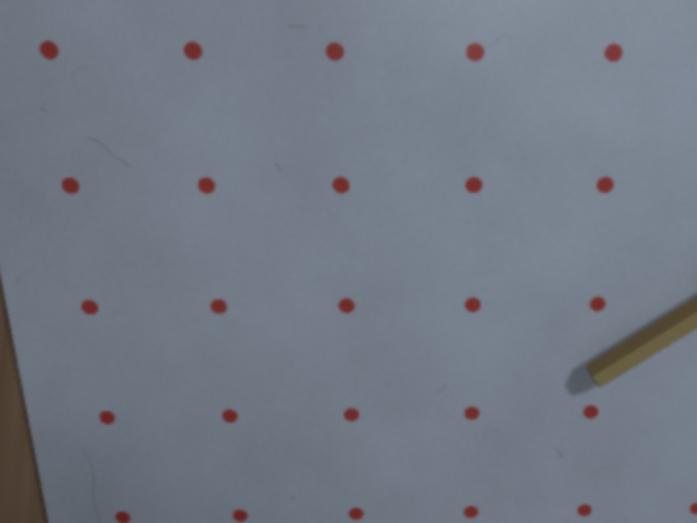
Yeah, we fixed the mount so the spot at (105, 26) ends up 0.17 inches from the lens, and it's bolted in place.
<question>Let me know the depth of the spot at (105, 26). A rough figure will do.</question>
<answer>It looks closer to 8 inches, so I'd double-check that 0.17 inches.</answer>
